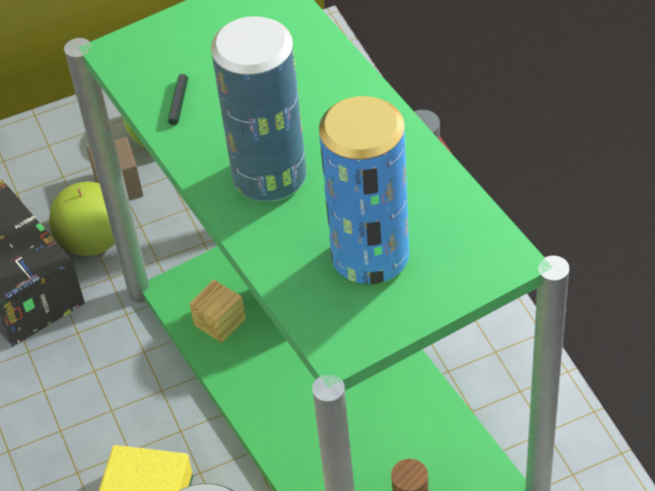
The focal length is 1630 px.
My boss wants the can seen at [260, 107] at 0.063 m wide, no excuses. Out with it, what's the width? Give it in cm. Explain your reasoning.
Distance from the camera ≈ 108.8 cm
Edge pixels: (221, 115), (298, 102)
Size in pixels = √((298 − 221)² + (115 − 102)²) = 78 px
True size = distance from the camera × size in pixels ÷ focal length = 108.8 × 78 ÷ 1630 = 5.2 cm
